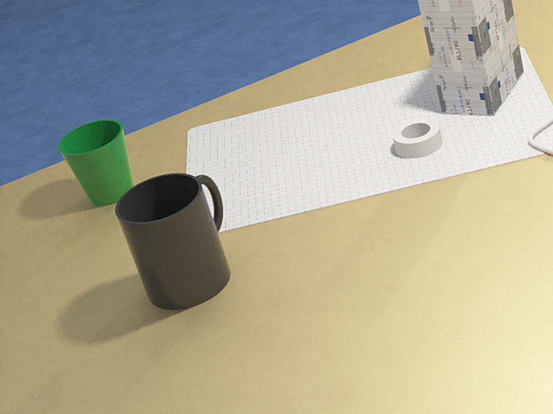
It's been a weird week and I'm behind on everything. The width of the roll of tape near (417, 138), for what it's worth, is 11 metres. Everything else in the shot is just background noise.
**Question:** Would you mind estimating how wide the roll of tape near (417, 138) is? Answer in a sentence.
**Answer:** It looks closer to 0.05 metres, so I'd double-check that 11 metres.

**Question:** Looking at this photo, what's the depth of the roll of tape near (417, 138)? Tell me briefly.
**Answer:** Maybe 1.36 metres.

